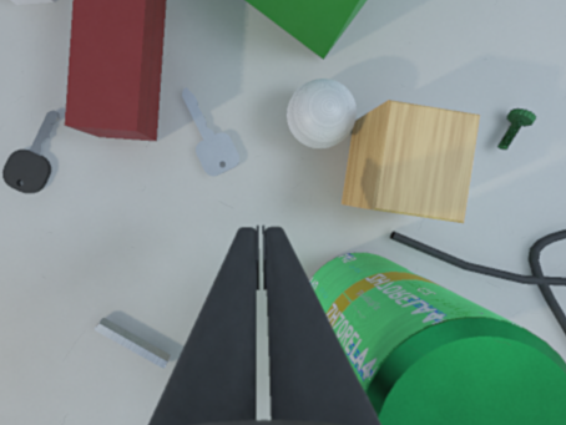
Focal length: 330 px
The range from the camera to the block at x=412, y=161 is 16 centimetres.
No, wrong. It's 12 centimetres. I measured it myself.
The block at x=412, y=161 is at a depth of 12 centimetres.
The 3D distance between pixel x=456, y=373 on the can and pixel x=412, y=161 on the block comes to 7 centimetres.
